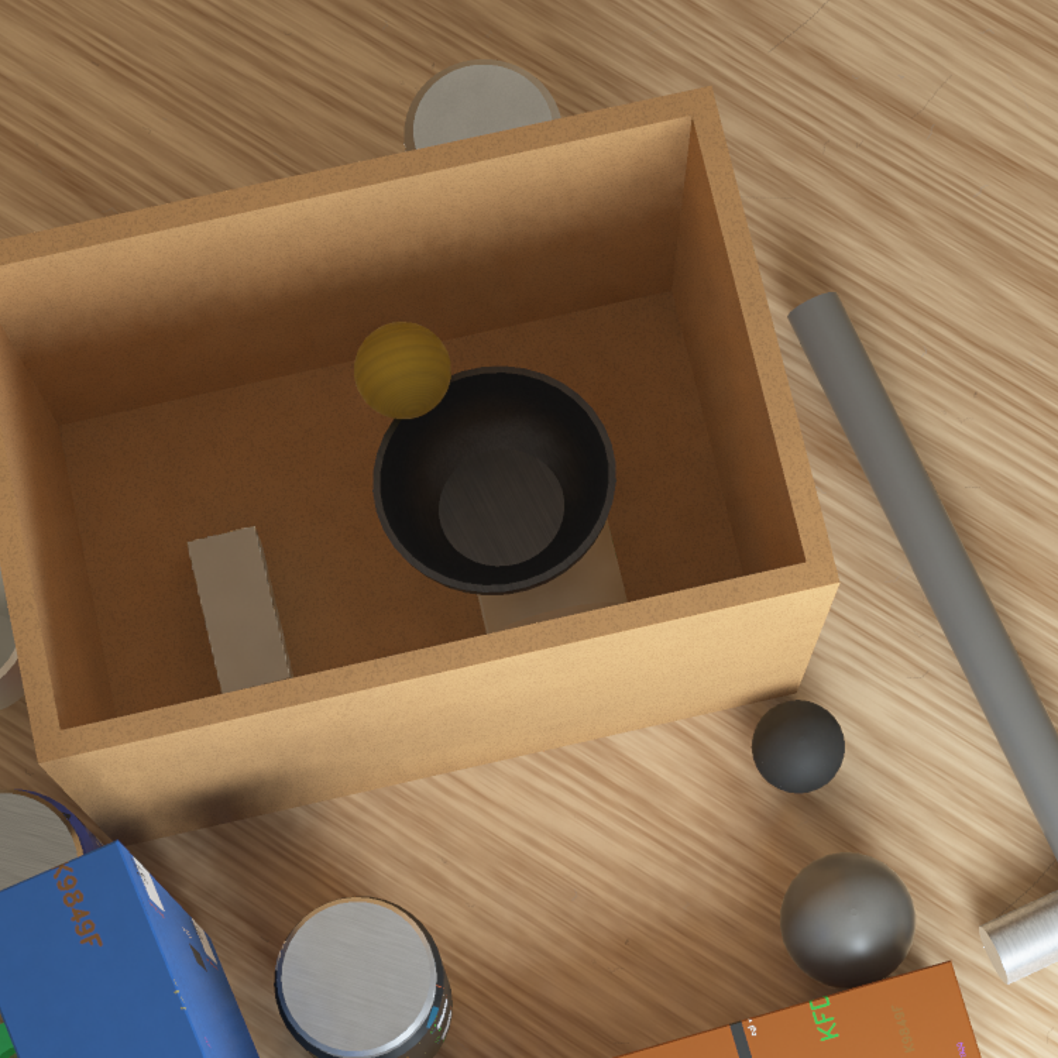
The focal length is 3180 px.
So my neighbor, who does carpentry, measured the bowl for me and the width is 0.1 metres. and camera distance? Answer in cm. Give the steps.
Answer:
Actual size ≈ 10.0 cm (given)
Edges: (402, 555), (592, 409)
Apparent size = √((592 − 402)² + (555 − 409)²) = 240 px
Depth = focal length × actual size / apparent size = 3180 × 10.0 / 240 = 132.5 cm
